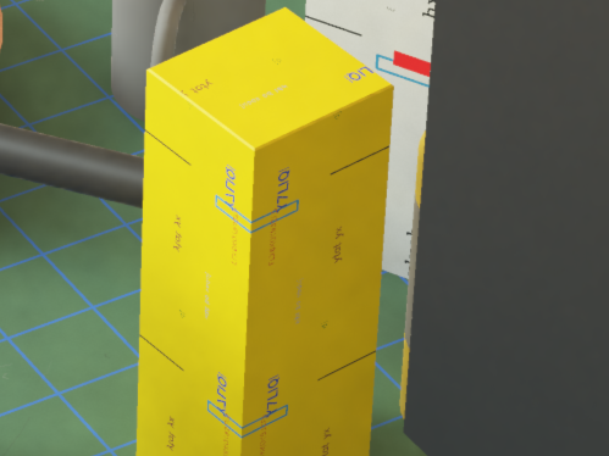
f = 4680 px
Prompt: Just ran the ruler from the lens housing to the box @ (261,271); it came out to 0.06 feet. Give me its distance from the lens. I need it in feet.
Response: About 6 feet, going by the photo. Is 0.06 feet a typo?

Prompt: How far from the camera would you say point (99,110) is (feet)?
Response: 7 feet

